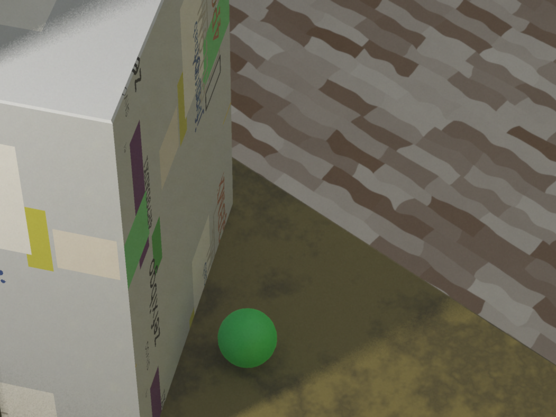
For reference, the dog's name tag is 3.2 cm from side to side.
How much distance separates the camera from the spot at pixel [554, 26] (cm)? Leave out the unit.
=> 228.5
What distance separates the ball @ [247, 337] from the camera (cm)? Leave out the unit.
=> 80.9
